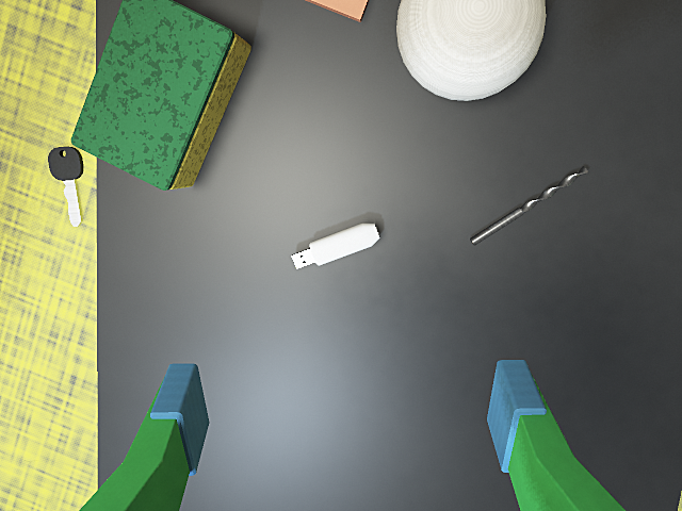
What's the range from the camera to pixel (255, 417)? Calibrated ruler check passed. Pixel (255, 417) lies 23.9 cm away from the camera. 23.9 cm from the camera.
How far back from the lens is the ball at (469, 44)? 16.1 cm from the camera.
